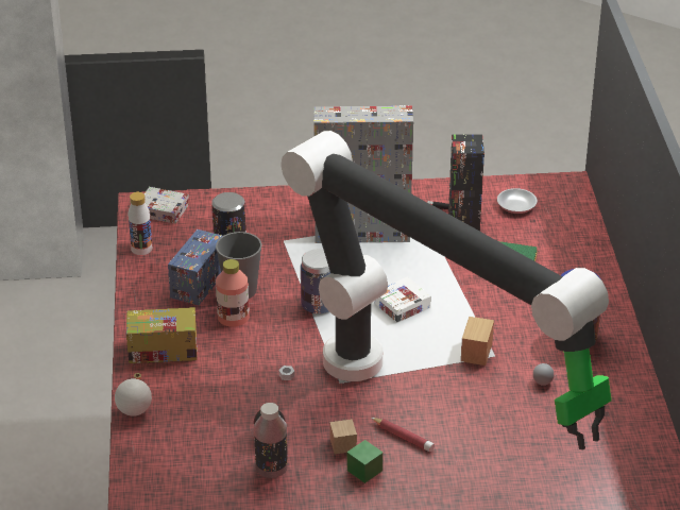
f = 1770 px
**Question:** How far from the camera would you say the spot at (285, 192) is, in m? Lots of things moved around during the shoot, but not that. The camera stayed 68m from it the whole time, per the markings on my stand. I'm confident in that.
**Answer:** That 68m doesn't fit this picture. I'd estimate 3.77m.

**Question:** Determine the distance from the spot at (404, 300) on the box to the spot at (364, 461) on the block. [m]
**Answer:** Approximately 0.47m

